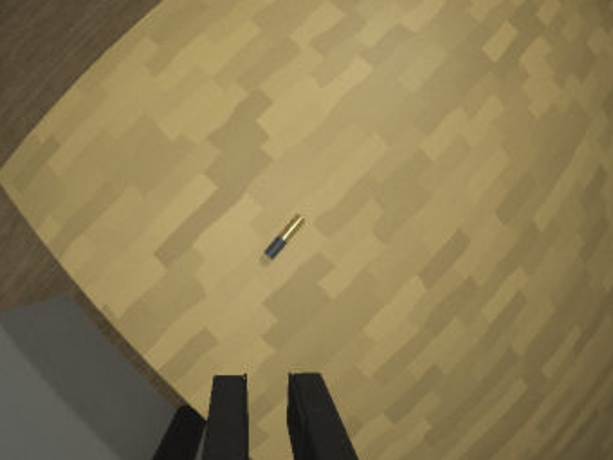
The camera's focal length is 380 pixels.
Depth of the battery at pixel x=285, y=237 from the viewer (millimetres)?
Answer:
323 millimeters
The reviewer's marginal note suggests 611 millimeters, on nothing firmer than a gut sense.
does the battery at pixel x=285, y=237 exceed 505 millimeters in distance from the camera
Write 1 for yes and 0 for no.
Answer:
0
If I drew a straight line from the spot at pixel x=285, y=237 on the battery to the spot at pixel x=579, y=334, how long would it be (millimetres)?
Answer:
375 millimeters
